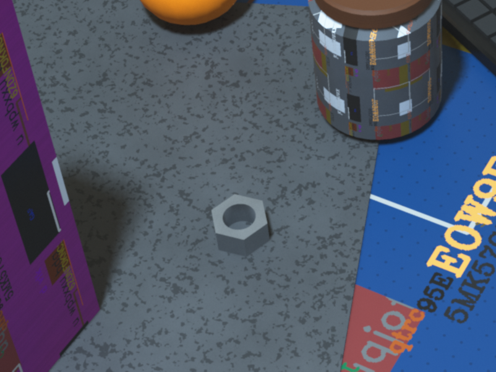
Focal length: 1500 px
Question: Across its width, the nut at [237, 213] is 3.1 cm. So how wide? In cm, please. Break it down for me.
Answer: True span = 3.1 cm (your figure)
There's nothing to calculate: the width is 3.1 cm.
